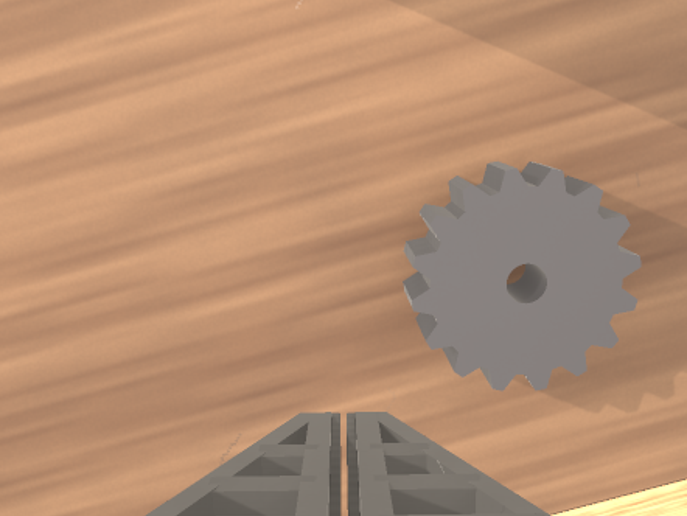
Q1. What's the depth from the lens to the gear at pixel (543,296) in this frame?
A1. 0.152 m

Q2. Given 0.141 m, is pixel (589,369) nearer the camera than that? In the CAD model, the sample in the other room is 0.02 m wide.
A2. no

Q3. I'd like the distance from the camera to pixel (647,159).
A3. 0.162 m

